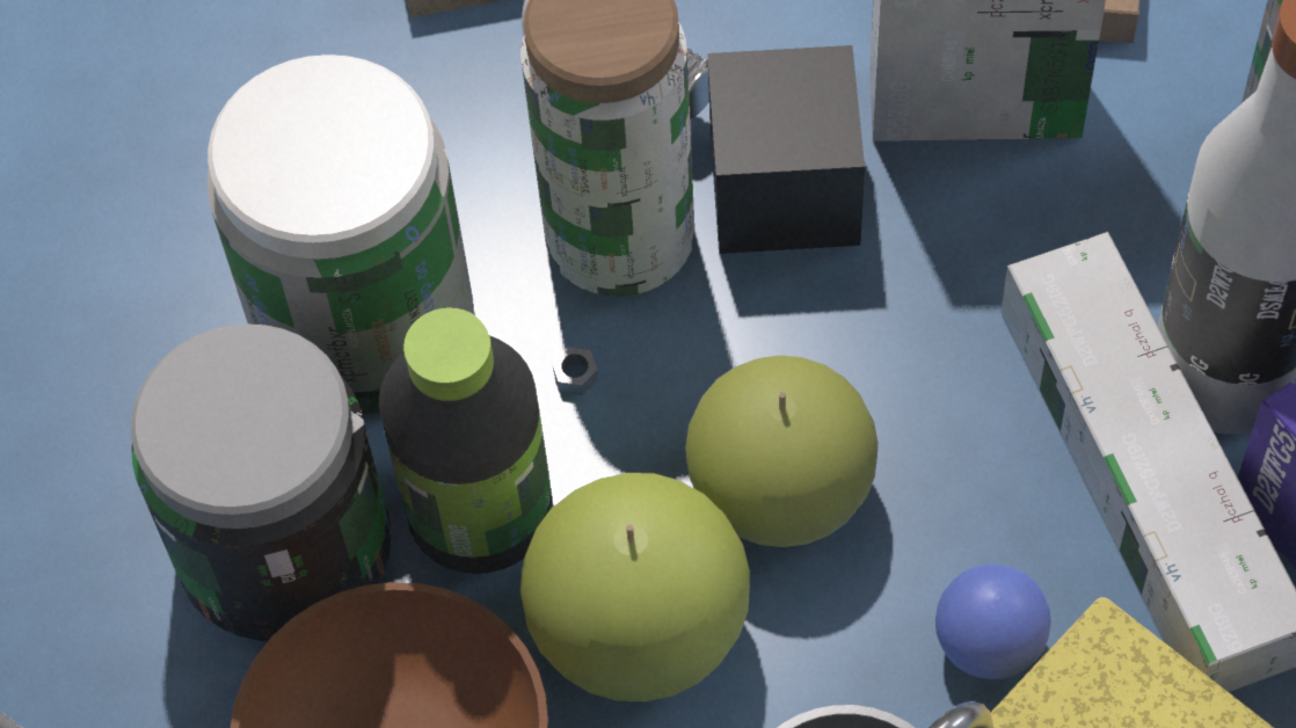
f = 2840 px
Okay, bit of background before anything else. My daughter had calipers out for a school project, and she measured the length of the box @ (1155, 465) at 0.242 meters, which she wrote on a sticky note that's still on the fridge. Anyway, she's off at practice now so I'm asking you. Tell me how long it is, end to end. 0.242 meters
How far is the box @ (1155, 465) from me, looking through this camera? 1.381 meters
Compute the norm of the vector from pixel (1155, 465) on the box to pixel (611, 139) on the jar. 0.307 meters
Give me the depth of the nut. 1.456 meters
